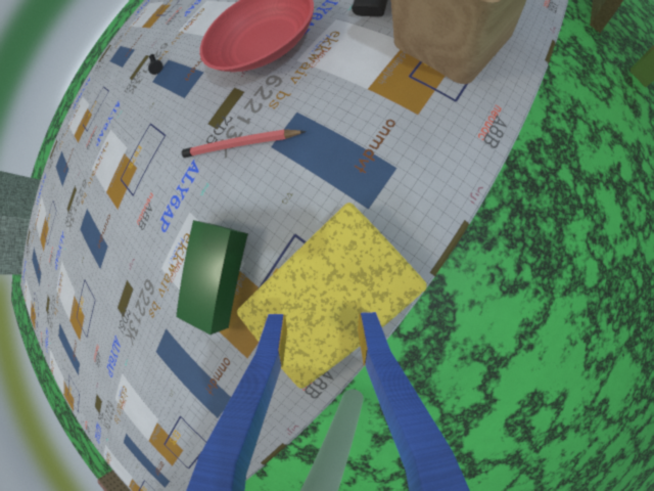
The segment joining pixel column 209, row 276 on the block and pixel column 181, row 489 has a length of 311 mm.
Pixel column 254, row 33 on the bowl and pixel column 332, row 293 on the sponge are 253 mm apart.
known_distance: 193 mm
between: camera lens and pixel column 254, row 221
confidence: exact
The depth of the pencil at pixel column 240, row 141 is 192 mm.
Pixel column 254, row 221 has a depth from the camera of 193 mm.
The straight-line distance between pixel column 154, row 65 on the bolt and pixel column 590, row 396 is 1854 mm.
